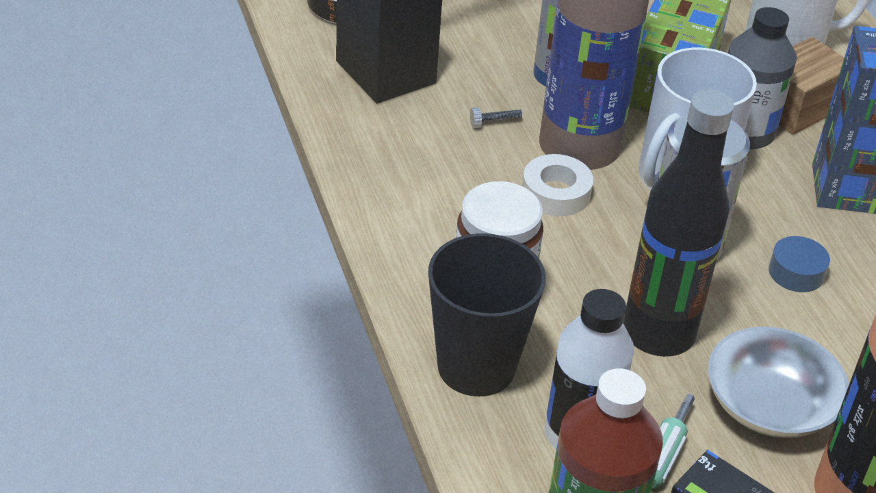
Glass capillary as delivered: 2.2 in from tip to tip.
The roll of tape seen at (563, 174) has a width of 2.4 in.
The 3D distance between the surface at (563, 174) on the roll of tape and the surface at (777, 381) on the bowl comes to 10.9 in.
